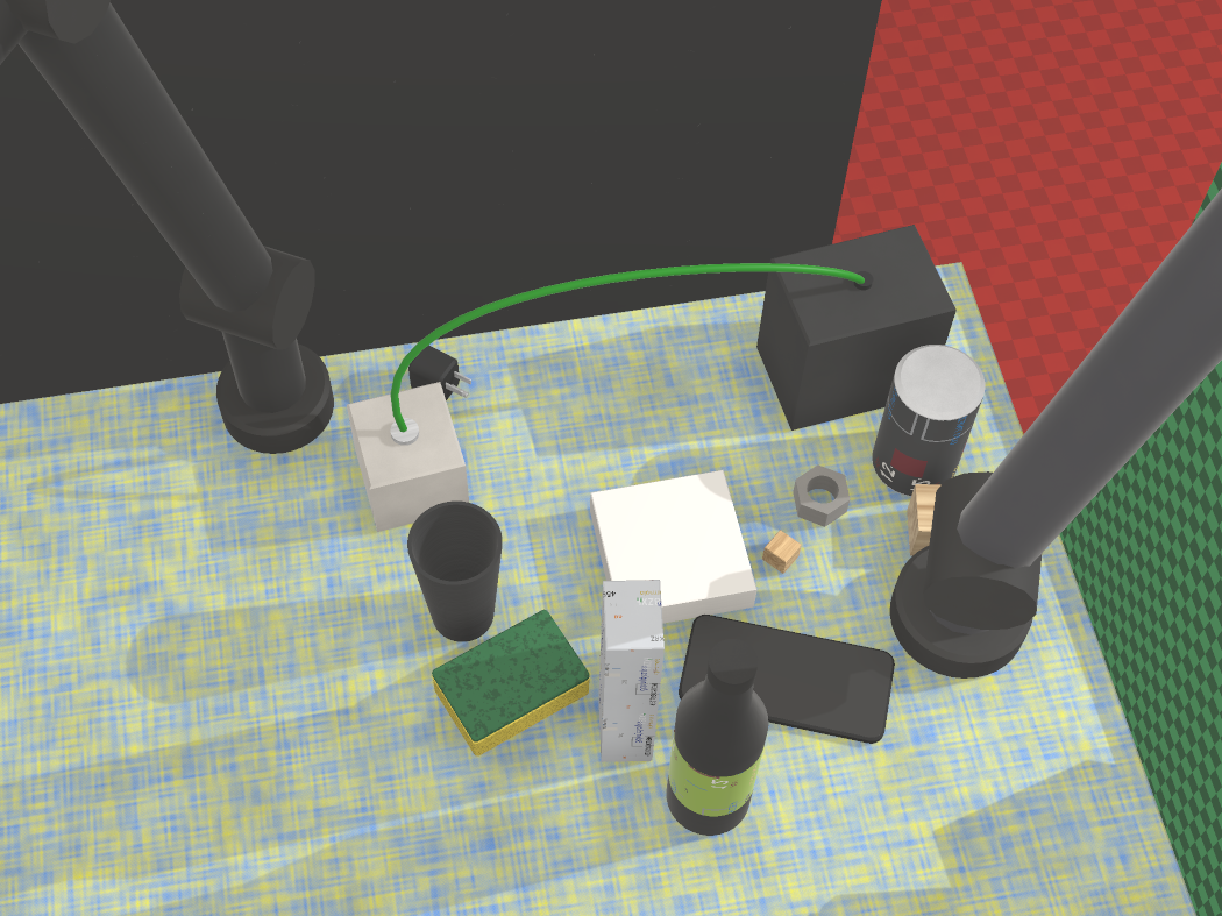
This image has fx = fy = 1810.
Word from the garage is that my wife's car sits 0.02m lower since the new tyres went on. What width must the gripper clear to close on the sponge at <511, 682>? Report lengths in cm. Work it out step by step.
Depth ≈ 131.0 cm
Edge pixels: (488, 640), (535, 723)
Size in the image = sqrt((535 - 488)^2 + (723 - 640)^2) = 95 px
Real size = depth * size in the image / focal length = 131.0 * 95 / 1810 = 6.9 cm
